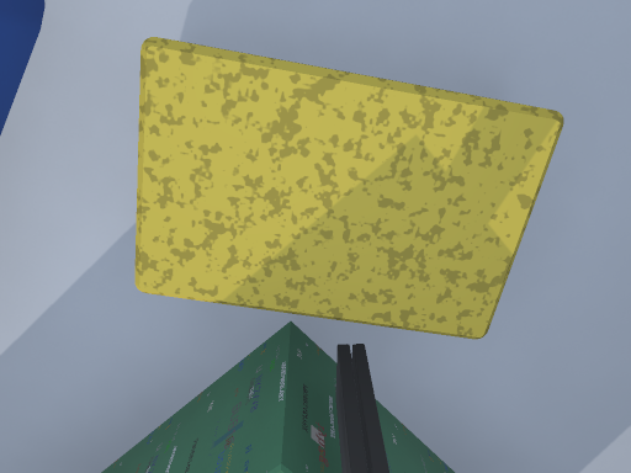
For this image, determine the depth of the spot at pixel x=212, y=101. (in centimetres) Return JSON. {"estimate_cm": 10.2}
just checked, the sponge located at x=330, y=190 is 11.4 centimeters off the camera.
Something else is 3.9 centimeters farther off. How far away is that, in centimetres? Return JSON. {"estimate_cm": 15.3}
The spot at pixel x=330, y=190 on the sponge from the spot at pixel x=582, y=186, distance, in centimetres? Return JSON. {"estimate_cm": 9.2}
